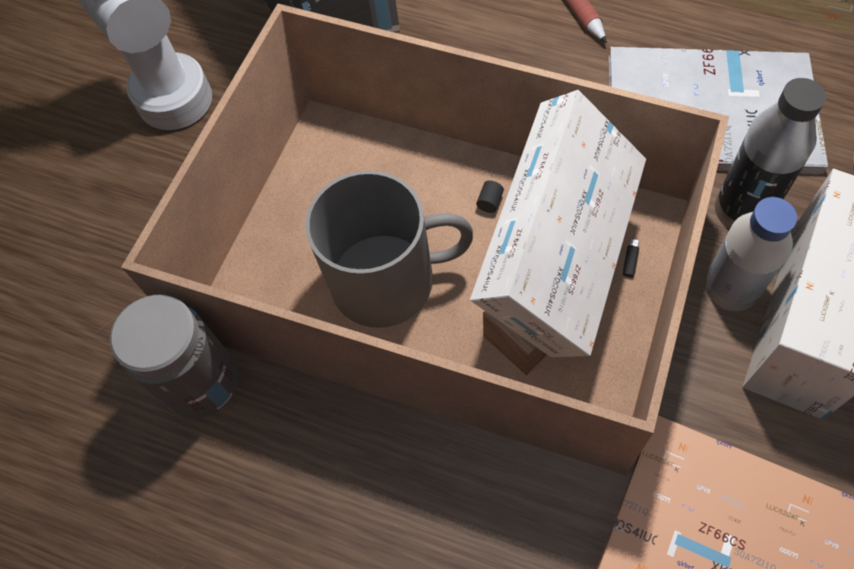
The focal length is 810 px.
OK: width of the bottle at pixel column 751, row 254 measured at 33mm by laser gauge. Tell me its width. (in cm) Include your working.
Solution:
Actual size = 3.3 cm, as given
There's nothing to calculate: the width is 3.3 cm.
